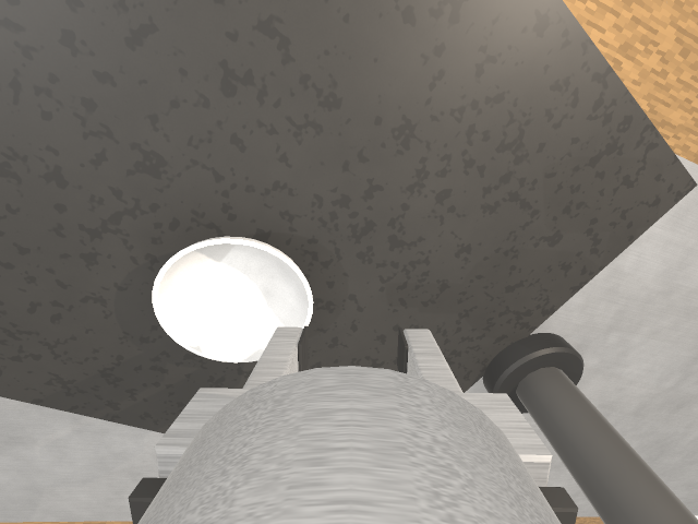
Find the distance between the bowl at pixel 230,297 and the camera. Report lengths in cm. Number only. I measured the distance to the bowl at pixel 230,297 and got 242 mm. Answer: 24.2
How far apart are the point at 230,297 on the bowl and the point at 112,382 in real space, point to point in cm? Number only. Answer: 13.8
